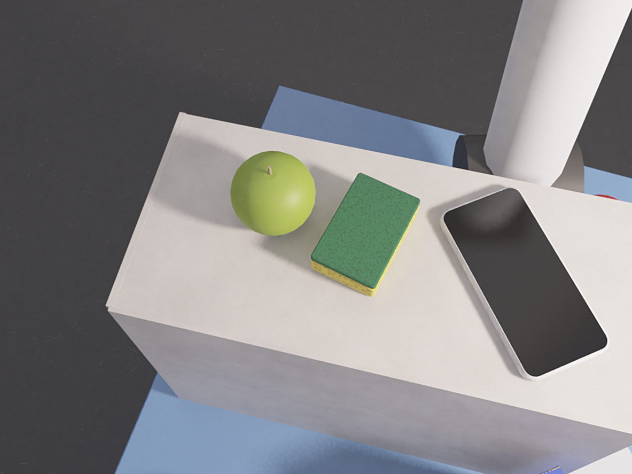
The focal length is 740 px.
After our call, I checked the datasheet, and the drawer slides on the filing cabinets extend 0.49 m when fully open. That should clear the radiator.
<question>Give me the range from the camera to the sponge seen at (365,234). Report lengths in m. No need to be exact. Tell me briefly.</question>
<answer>The range from the camera to the sponge seen at (365,234) is 0.59 m.</answer>
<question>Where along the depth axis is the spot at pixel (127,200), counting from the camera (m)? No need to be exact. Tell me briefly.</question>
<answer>The spot at pixel (127,200) has a depth from the camera of 1.81 m.</answer>
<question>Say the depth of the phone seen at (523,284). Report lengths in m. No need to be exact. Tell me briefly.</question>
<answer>The distance from the camera to the phone seen at (523,284) is 0.59 m.</answer>
